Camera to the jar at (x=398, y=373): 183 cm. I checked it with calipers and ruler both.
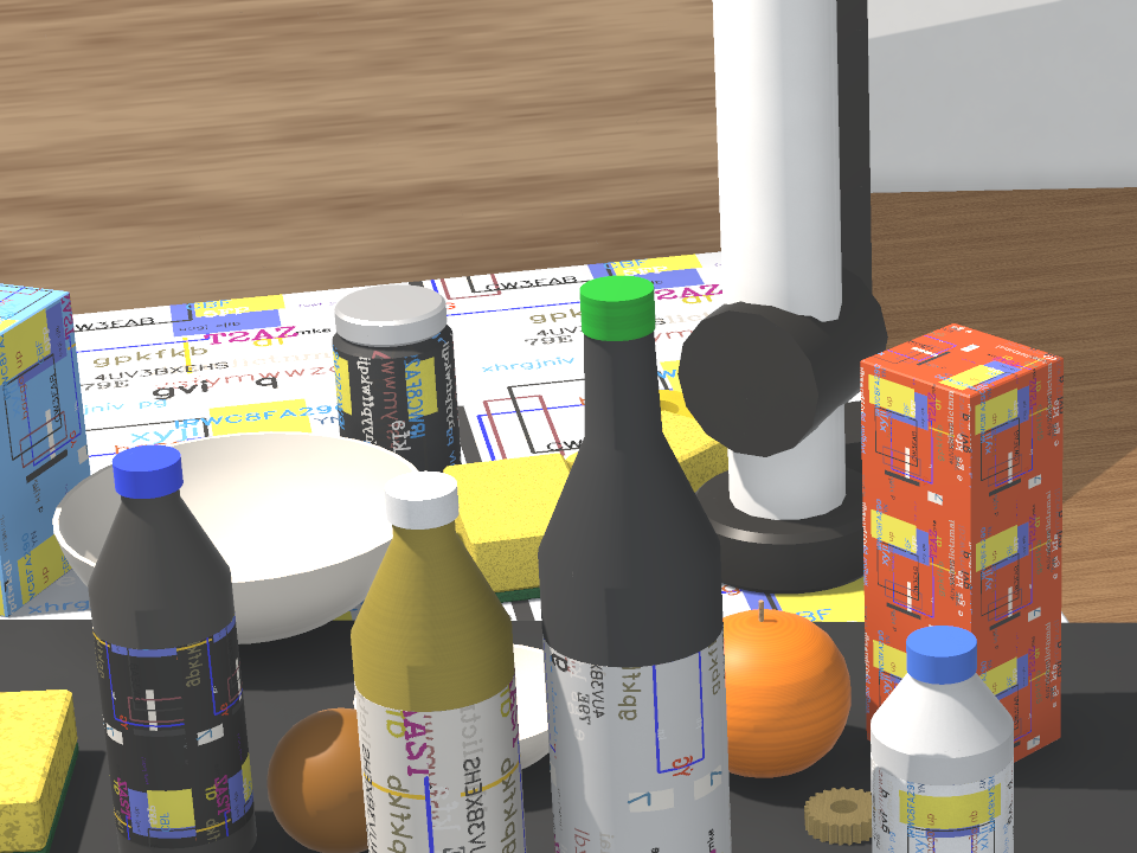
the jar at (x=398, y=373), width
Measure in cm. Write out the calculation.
Distance = 183.0 cm (from the question)
Edge pixels: (336, 384), (455, 375)
Span in pixels = √((455 - 336)² + (384 - 375)²) = 119 px
Focal length ≈ 3310 px
Actual span = distance · span in pixels / focal length = 183.0 · 119 / 3310 = 6.6 cm
